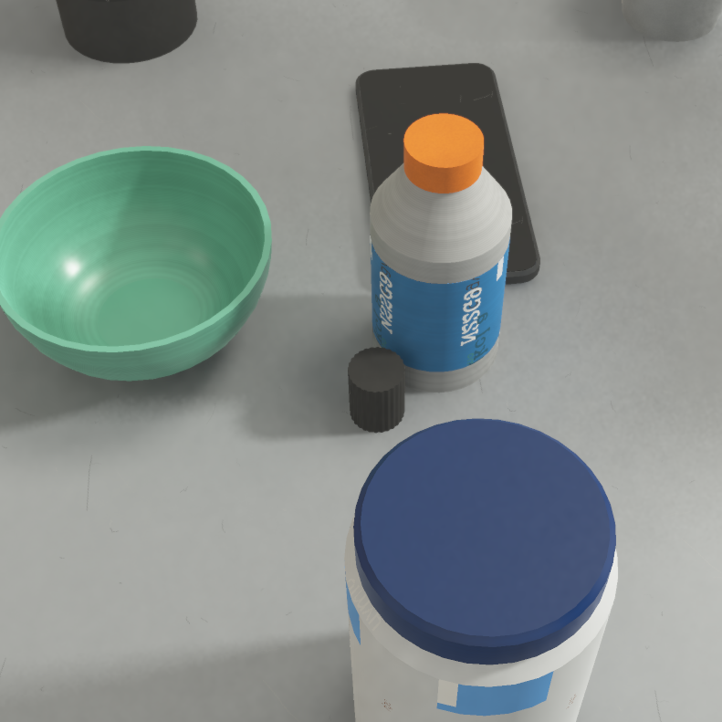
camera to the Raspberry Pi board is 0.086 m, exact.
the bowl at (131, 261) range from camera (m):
0.57
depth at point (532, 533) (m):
0.33
